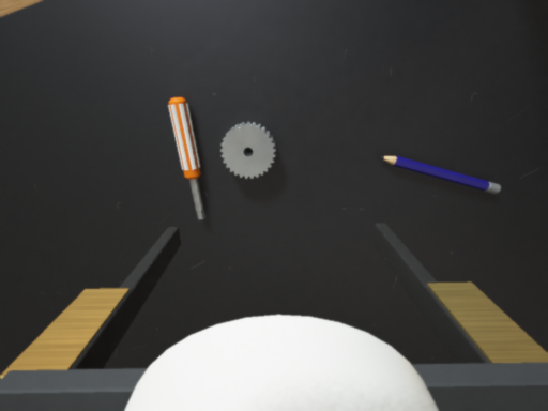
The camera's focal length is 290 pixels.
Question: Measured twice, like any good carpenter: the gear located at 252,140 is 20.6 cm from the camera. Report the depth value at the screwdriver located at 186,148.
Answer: 21.1 cm

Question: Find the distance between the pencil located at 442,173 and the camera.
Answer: 22.5 cm

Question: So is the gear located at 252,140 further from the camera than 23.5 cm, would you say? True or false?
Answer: false

